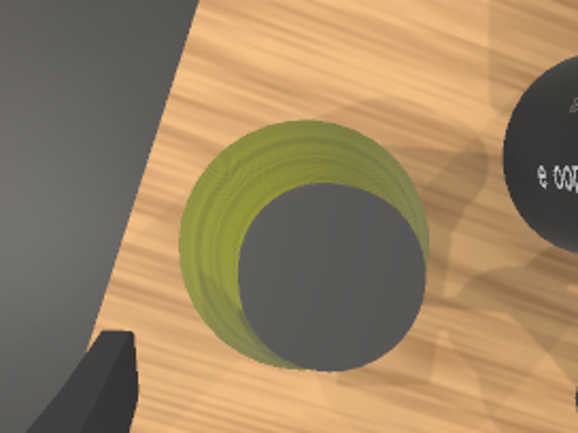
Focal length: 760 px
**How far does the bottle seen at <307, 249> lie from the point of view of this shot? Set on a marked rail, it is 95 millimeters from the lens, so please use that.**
95 millimeters

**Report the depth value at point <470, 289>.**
222 millimeters

